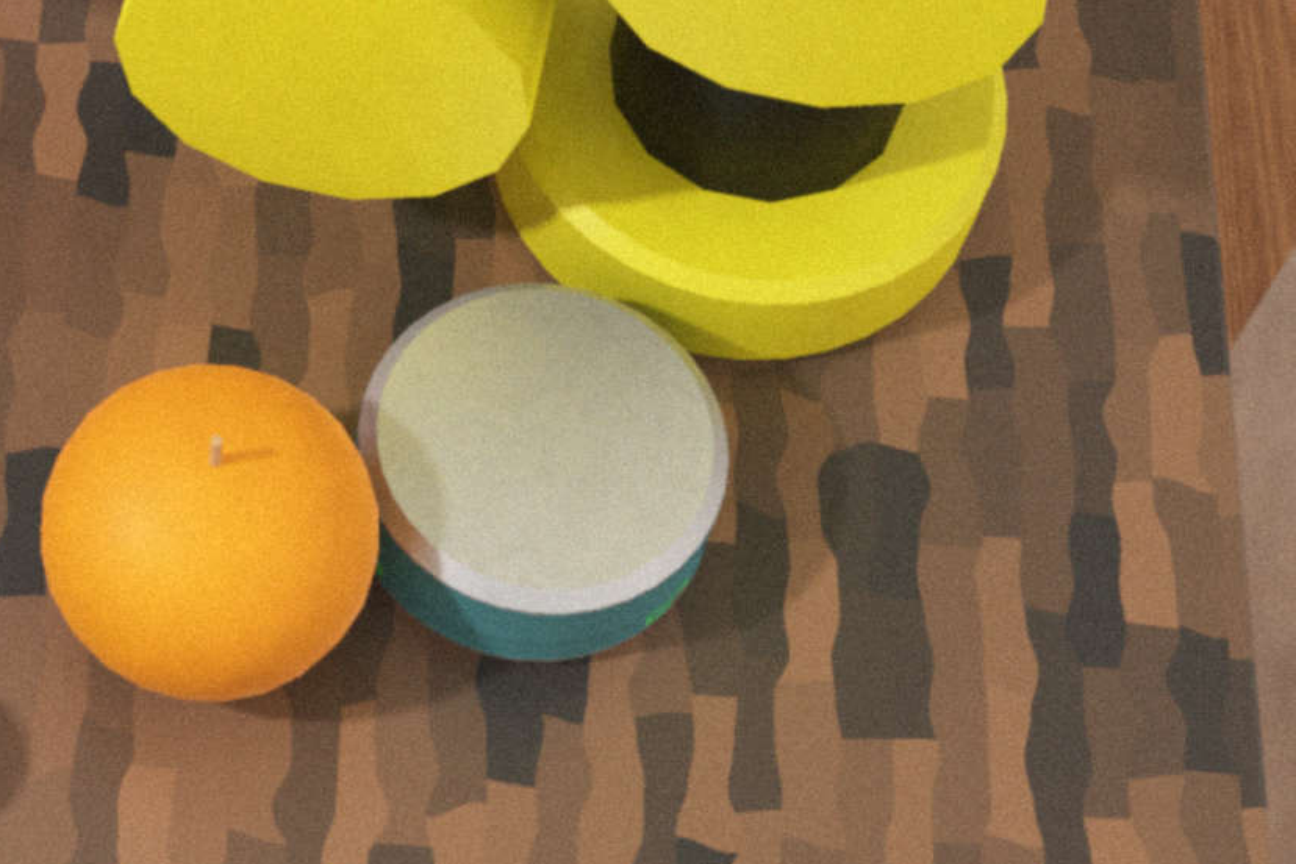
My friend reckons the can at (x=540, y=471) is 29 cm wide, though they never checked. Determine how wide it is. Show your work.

Depth ~ 77.9 cm
Edge pixels: (374, 496), (726, 443)
Span in pixels = sqrt((726 - 374)**2 + (496 - 443)**2) = 356 px
Focal length ~ 3430 px
Real span = depth * span in pixels / focal length = 77.9 * 356 / 3430 = 8.1 cm
